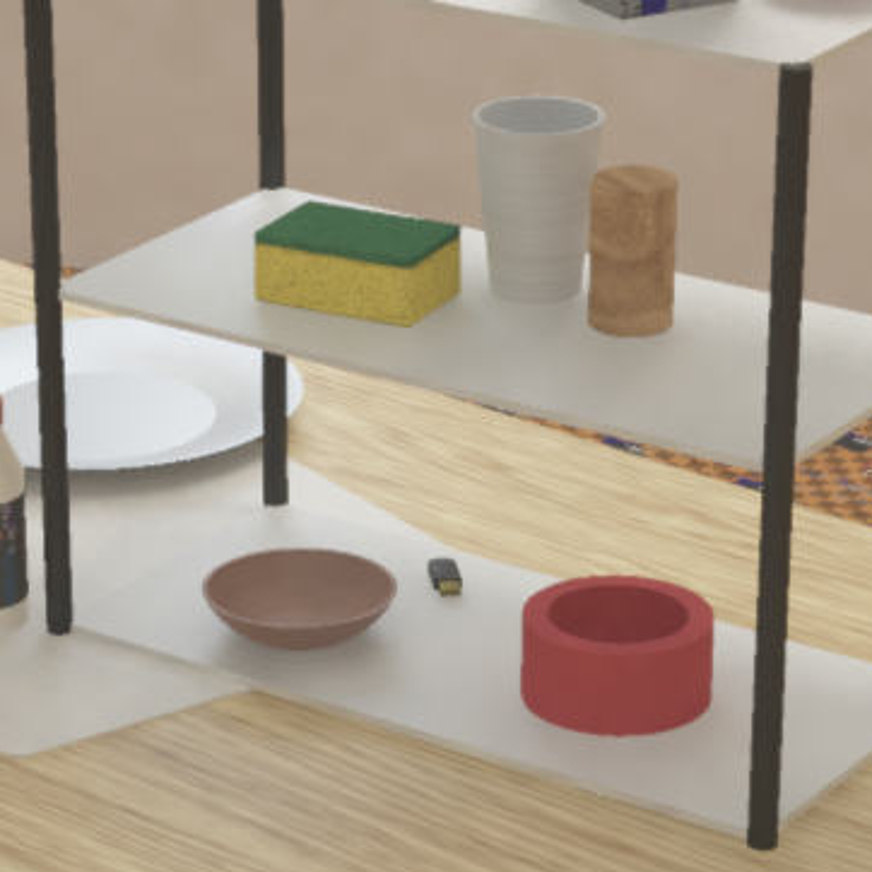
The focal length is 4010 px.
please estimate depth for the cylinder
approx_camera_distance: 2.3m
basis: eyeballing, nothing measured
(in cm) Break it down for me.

True span ≈ 4.2 cm
Edges: (591, 250), (673, 252)
Span in the image = √((673 − 591)² + (252 − 250)²) = 82 px
Distance from the camera = focal length × true span ÷ span in the image = 4010 × 4.2 ÷ 82 = 205.4 cm
